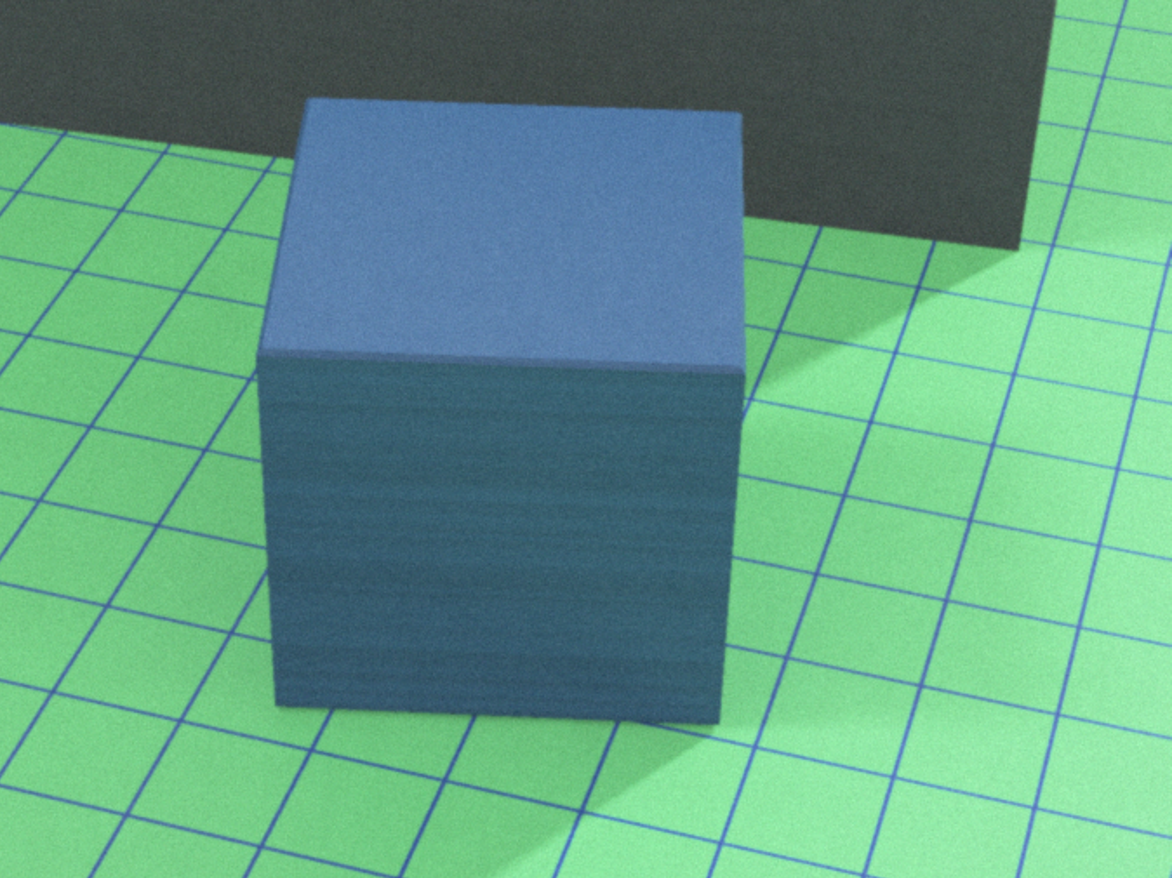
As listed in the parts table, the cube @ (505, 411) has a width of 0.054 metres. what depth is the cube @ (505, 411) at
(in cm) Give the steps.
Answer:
True size = 5.4 cm (your figure)
Edge pixels: (258, 403), (741, 419)
Apparent size = √((741 − 258)² + (419 − 403)²) = 483 px
Focal length ≈ 2970 px
Depth = focal length × true size / apparent size = 2970 × 5.4 / 483 = 33.2 cm
